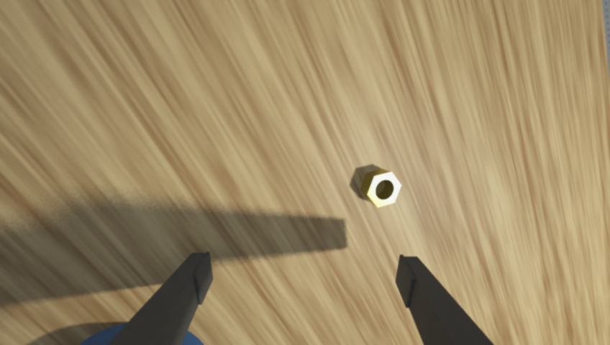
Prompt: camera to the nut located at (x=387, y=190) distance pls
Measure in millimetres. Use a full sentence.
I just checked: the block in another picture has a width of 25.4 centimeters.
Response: The distance from the camera to the nut located at (x=387, y=190) is 139 millimetres.

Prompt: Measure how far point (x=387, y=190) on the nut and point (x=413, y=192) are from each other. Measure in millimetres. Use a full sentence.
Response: Measured point to point, point (x=387, y=190) on the nut and point (x=413, y=192) are 20 millimetres apart.

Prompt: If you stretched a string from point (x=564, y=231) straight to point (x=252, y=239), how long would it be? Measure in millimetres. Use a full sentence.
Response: Measured in 3D, the distance from point (x=564, y=231) to point (x=252, y=239) is 214 millimetres.

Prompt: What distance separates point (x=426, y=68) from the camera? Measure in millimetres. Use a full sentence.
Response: In camera coordinates, point (x=426, y=68) has a depth of 134 millimetres.

